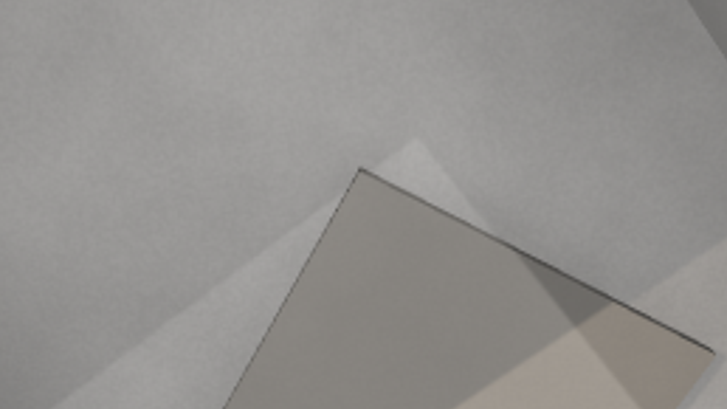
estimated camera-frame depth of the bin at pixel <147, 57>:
13.2 cm
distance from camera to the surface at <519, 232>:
14 cm
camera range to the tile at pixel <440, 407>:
14.8 cm
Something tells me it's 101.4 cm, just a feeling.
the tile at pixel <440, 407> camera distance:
14.8 cm
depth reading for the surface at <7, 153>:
13.7 cm
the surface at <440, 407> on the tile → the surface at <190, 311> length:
4.2 cm
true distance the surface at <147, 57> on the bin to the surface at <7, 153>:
2.5 cm
